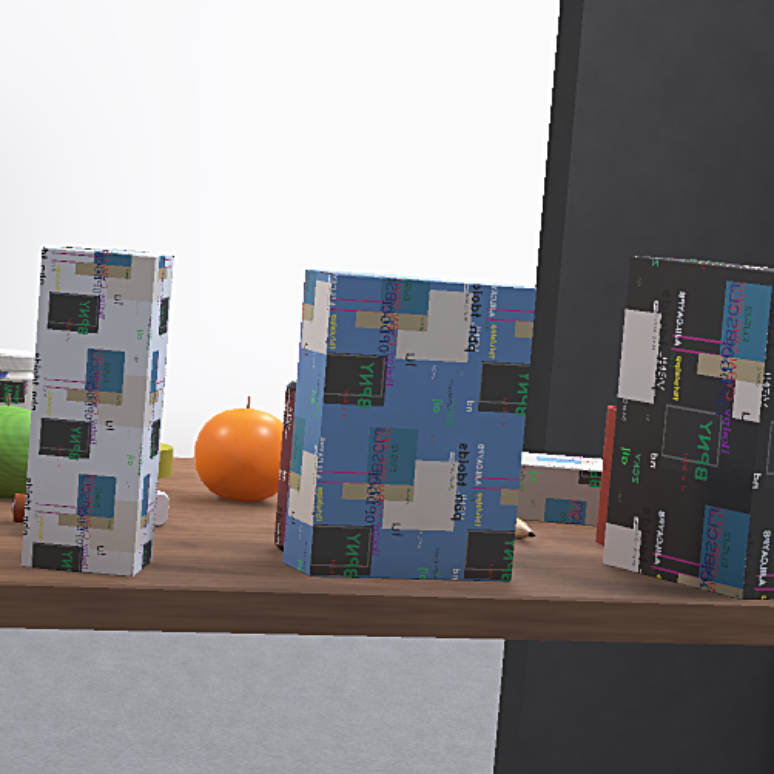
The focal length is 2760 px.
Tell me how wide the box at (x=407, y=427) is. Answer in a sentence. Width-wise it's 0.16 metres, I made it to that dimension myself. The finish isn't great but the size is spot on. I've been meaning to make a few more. The width of the box at (x=407, y=427) is 0.16 metres.
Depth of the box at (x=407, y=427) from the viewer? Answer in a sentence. The camera is separated from the box at (x=407, y=427) by 1.88 metres.
